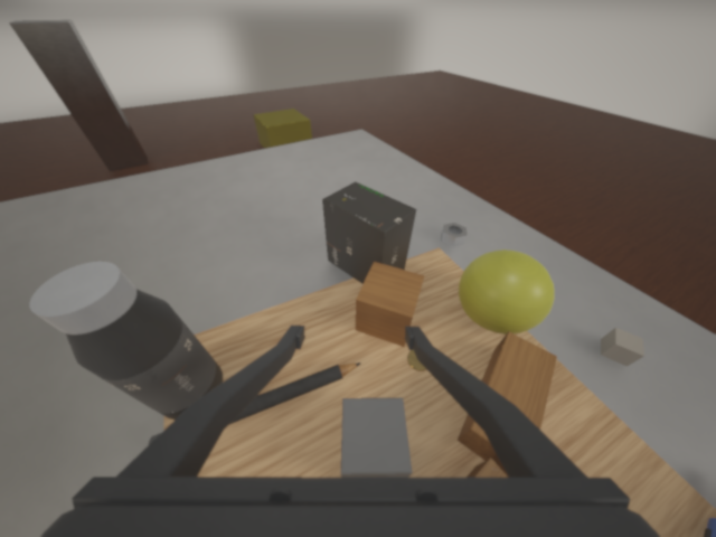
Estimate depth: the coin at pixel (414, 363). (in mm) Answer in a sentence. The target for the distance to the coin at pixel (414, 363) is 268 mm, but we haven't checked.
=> In camera coordinates, the coin at pixel (414, 363) has a depth of 204 mm.
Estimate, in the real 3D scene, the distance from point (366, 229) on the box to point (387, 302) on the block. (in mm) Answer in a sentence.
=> Point (366, 229) on the box and point (387, 302) on the block are 60 mm apart.
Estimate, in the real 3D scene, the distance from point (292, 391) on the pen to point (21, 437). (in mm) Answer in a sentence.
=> The segment joining point (292, 391) on the pen and point (21, 437) has a length of 172 mm.
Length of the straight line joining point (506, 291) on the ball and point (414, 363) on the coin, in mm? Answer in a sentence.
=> A string stretched from point (506, 291) on the ball to point (414, 363) on the coin would measure 84 mm.
